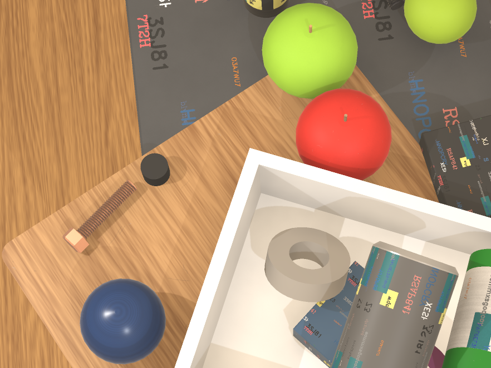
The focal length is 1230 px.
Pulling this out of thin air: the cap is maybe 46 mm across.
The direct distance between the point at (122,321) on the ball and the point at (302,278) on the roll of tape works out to 140 mm.
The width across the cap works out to 23 mm.
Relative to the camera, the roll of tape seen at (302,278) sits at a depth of 940 mm.
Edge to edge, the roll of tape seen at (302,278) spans 64 mm.
